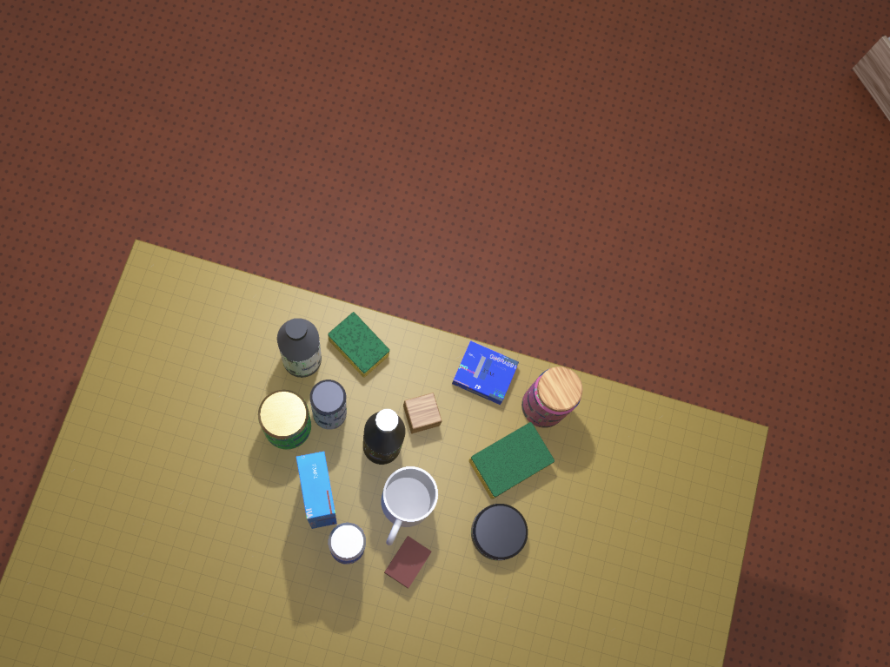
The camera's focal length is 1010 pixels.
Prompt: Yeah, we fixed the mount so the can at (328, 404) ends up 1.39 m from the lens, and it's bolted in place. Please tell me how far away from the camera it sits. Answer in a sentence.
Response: The stated value is 1.39 m.

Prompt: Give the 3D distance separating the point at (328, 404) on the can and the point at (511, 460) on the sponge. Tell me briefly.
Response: 0.29 m

